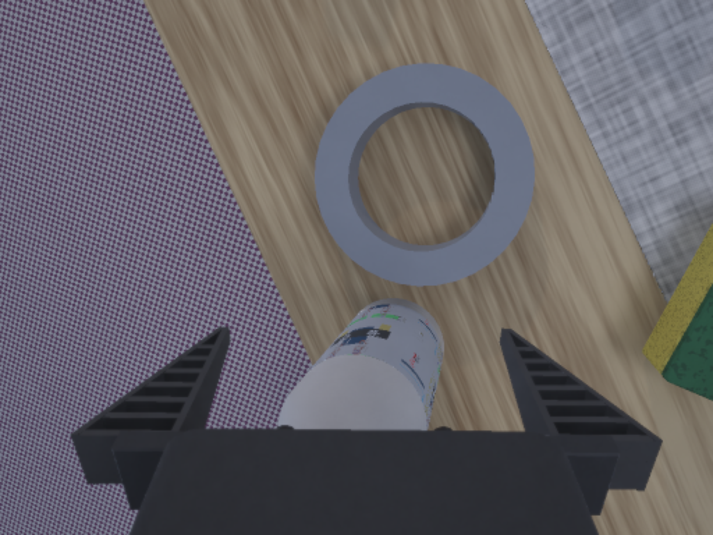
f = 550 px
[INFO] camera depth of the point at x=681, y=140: 272 mm
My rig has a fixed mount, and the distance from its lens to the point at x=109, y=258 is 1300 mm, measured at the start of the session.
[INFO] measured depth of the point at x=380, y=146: 304 mm
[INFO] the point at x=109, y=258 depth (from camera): 1300 mm
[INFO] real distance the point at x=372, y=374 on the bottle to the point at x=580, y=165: 163 mm
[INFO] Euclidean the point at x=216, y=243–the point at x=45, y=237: 453 mm
